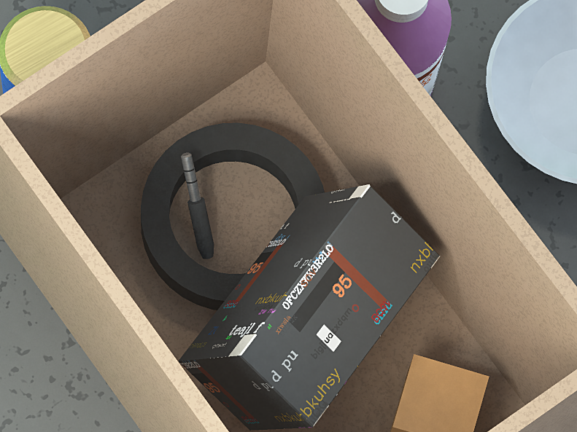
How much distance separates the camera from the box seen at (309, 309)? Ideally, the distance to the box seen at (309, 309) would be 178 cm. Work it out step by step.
Actual span ≈ 14.7 cm
Opposite edges: (231, 412), (390, 205)
Apparent span = √((390 - 231)² + (412 - 205)²) = 261 px
Focal length ≈ 3100 px
Distance = focal length · actual span / apparent span = 3100 · 14.7 / 261 = 174.6 cm
